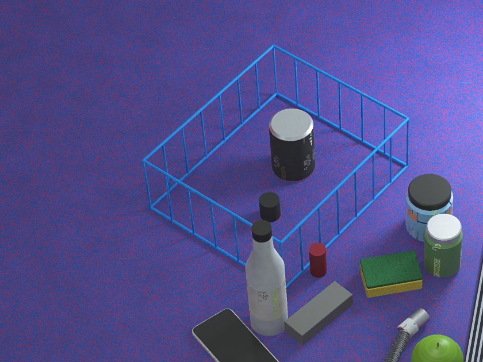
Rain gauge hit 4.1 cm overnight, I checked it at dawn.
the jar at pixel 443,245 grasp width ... 6 cm
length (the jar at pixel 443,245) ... 11 cm
